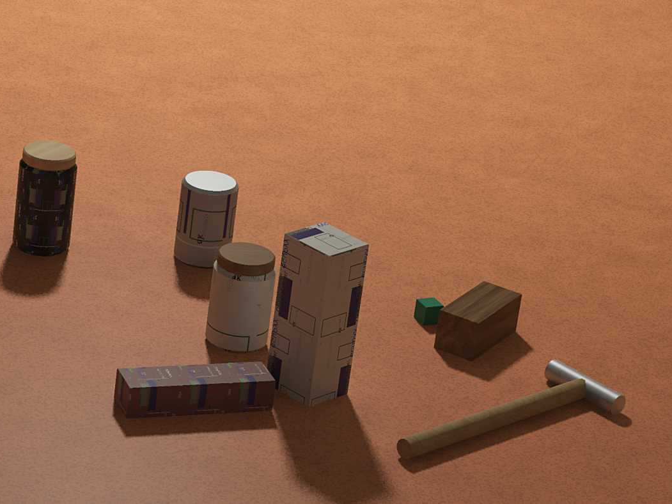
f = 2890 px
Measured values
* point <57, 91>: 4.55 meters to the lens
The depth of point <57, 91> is 4.55 meters.
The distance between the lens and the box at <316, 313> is 3.61 meters.
